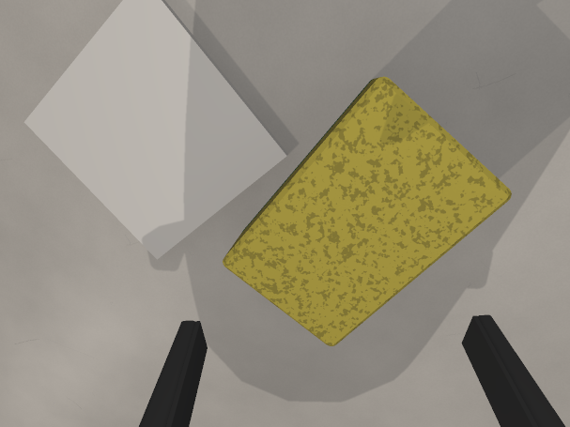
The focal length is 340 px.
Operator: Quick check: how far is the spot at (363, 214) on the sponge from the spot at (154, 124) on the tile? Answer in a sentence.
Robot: The direct distance between the spot at (363, 214) on the sponge and the spot at (154, 124) on the tile works out to 4.1 in.
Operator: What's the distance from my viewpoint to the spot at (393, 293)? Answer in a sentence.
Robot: The spot at (393, 293) has a depth from the camera of 5.3 in.
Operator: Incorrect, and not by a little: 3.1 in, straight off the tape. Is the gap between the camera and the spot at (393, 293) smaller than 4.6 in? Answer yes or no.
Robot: yes
